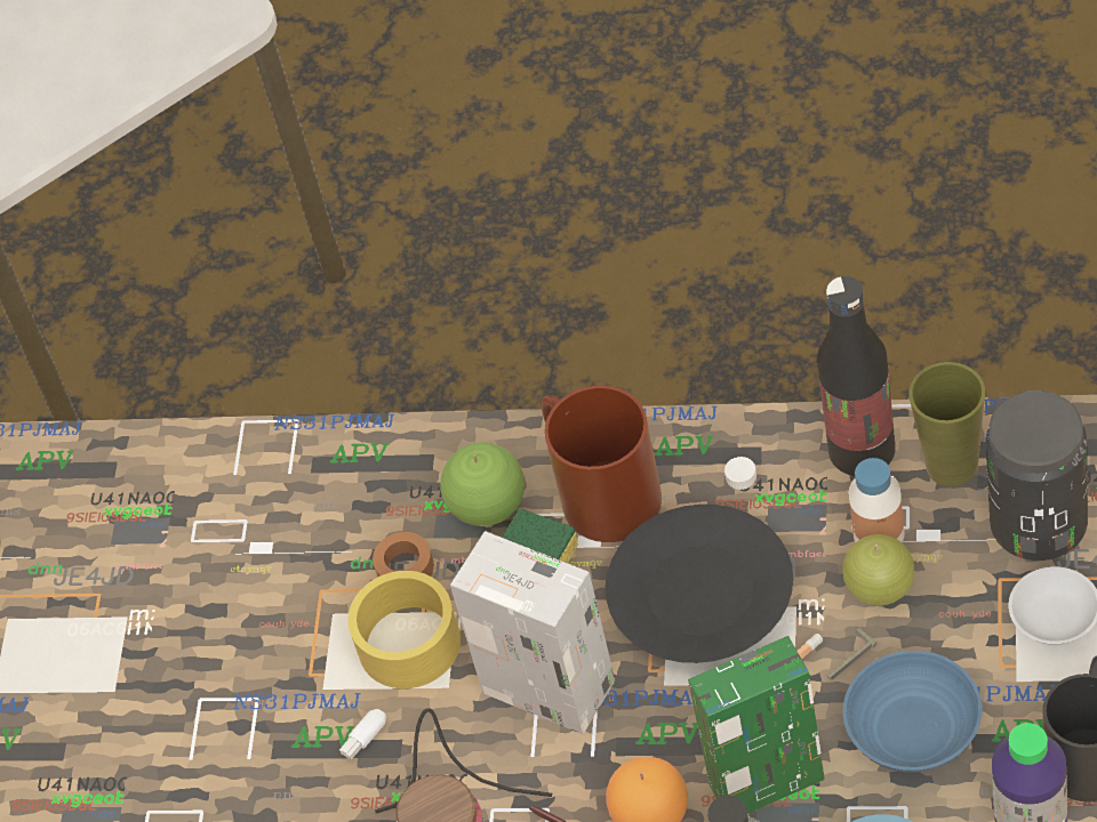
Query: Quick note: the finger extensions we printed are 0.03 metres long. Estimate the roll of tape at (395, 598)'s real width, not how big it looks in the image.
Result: 0.09 metres
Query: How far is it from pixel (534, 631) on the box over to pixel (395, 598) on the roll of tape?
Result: 0.23 metres
